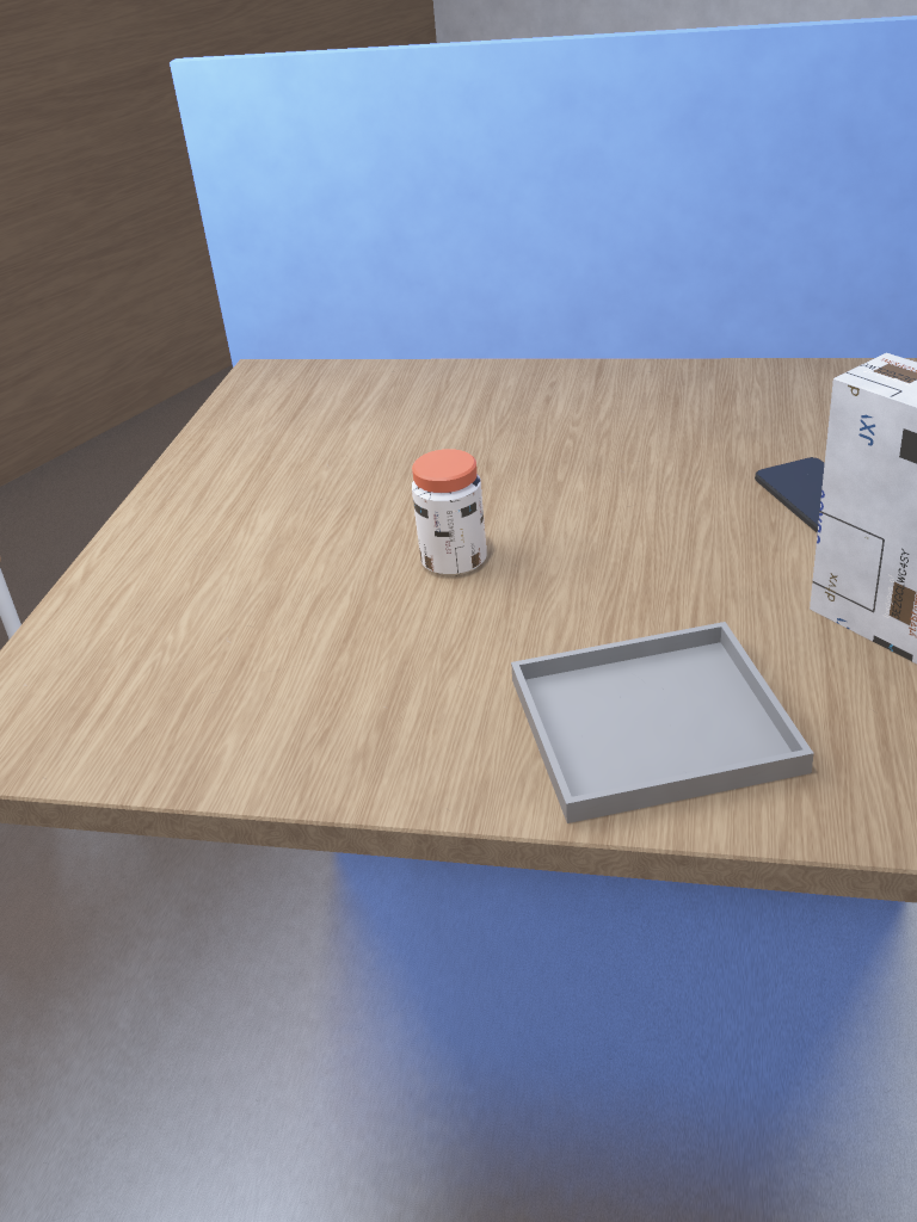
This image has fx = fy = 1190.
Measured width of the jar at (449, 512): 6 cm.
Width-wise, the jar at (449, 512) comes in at 6 cm.
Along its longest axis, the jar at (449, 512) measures 11 cm.
